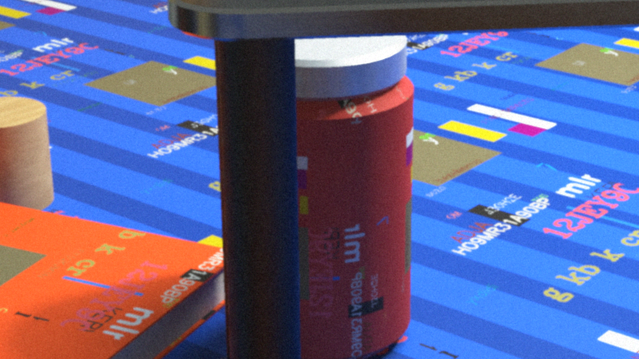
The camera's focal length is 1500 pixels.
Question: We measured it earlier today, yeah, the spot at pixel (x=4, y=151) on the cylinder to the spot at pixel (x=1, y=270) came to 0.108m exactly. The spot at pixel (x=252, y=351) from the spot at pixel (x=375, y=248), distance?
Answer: 0.174m.

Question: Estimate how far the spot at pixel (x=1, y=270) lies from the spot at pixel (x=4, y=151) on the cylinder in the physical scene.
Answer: 0.108m.

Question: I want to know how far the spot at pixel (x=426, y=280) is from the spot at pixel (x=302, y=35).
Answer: 0.322m.

